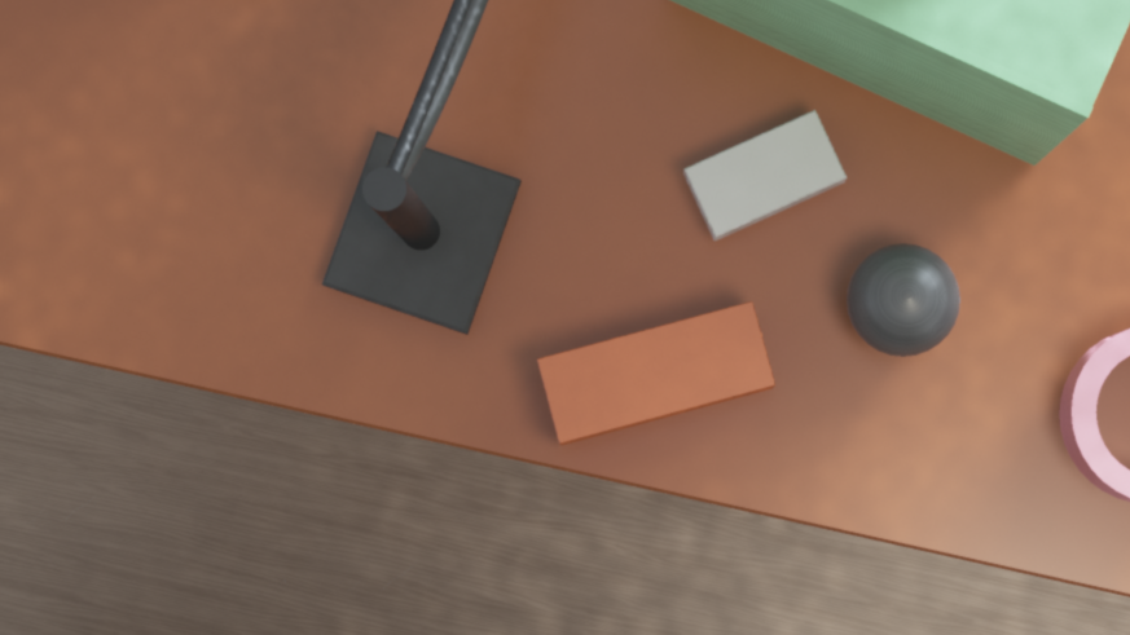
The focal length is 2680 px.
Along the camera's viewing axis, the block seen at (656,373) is 156 cm out.
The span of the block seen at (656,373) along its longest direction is 13 cm.
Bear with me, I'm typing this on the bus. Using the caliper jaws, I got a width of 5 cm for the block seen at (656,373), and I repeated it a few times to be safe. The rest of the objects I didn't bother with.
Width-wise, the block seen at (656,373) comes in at 5 cm.
